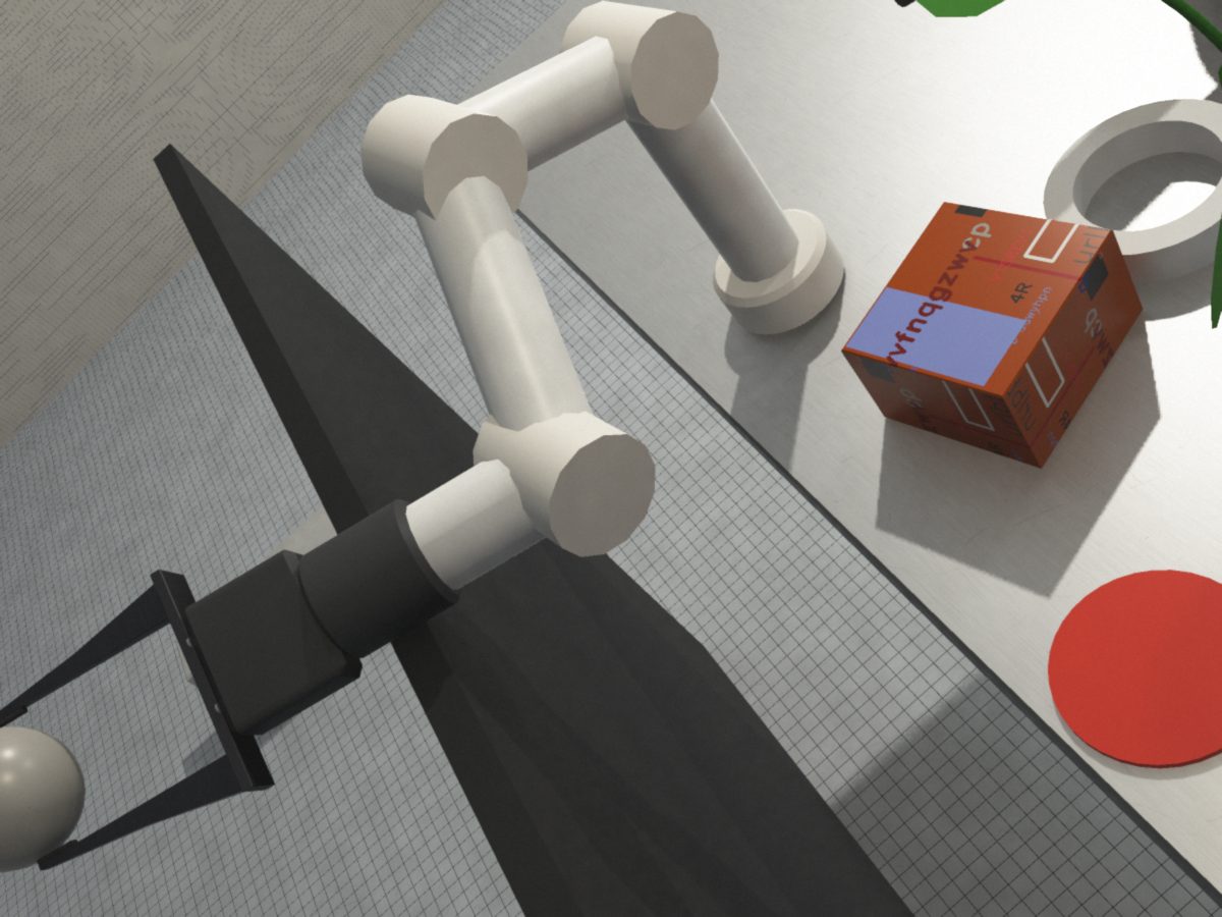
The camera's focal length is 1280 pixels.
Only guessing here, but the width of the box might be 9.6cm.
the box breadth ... 11.4cm
